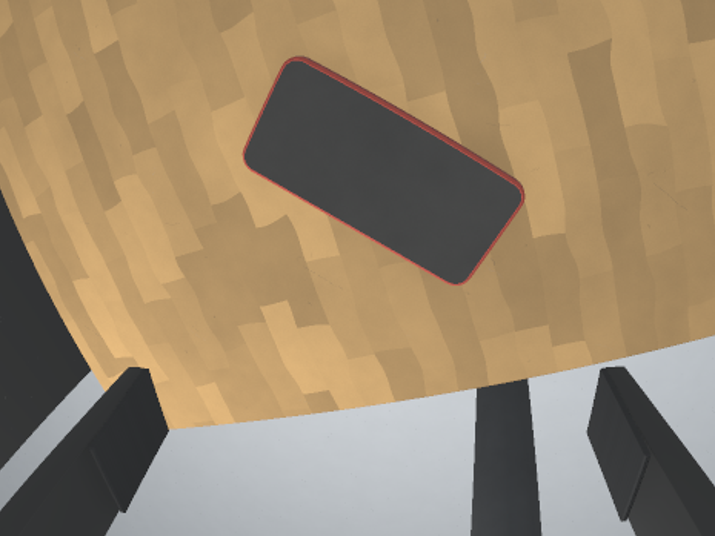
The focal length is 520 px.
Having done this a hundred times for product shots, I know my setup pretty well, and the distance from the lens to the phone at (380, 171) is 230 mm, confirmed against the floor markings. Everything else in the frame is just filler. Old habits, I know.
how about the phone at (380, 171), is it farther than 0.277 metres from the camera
No
